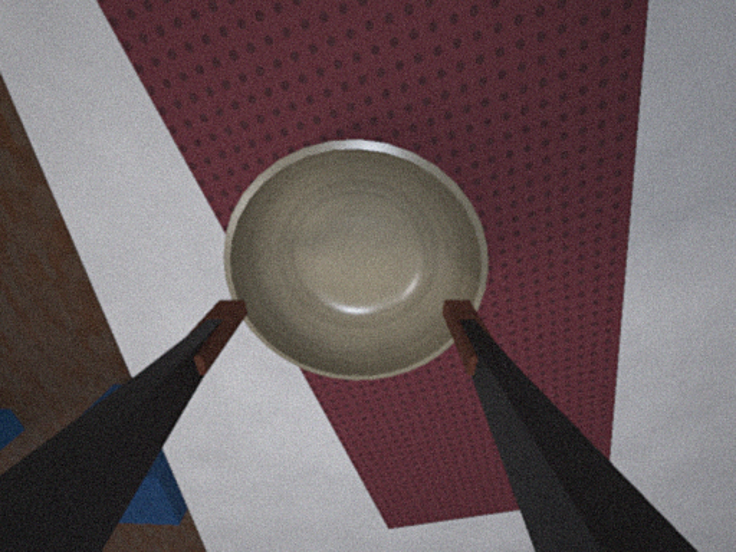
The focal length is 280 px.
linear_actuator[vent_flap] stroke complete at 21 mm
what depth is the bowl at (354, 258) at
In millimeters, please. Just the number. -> 163
